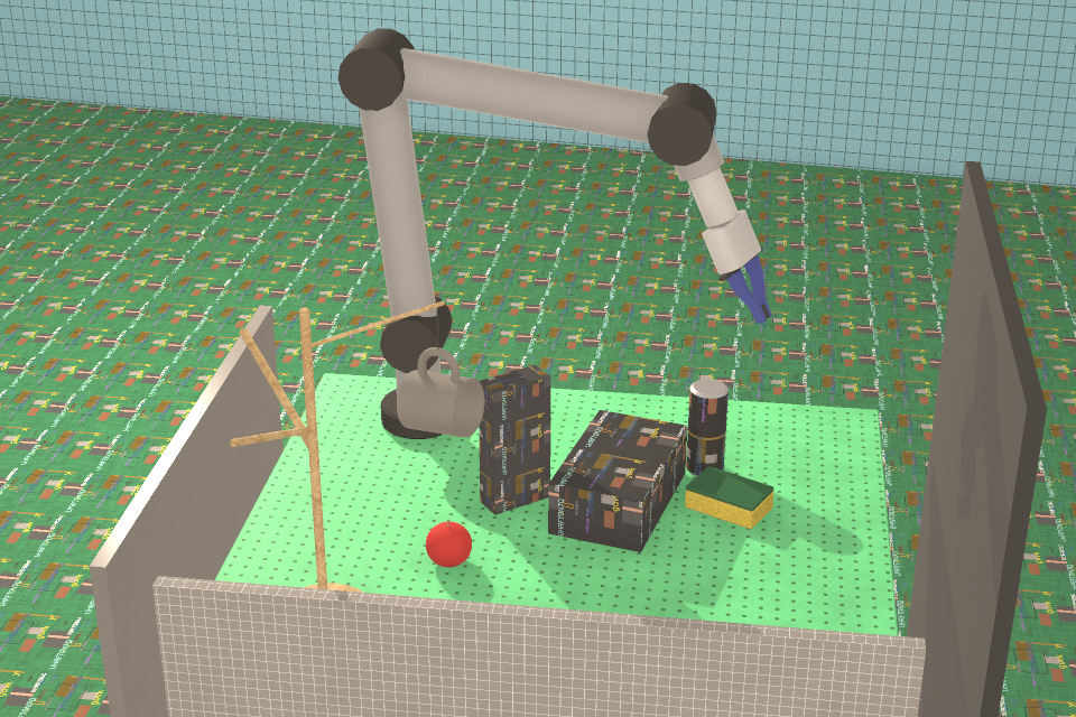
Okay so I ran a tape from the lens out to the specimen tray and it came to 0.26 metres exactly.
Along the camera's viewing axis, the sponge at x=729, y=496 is 2.28 metres out.
